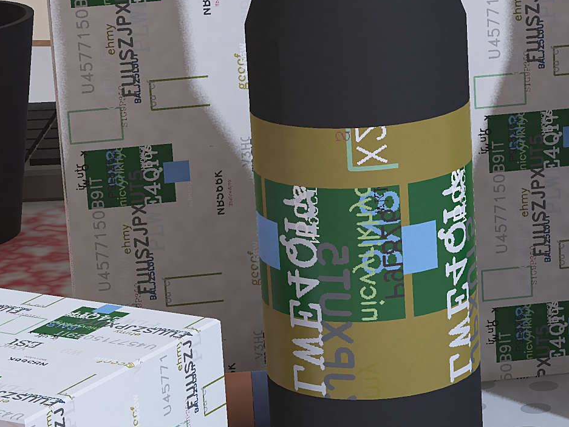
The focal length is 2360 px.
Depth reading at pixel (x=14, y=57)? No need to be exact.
Estimated at 93 cm.
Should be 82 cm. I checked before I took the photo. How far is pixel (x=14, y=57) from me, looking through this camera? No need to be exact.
The answer is 82 cm.
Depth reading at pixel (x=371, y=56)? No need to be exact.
It's 54 cm away.
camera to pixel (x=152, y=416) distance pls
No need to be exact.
That's 53 cm.
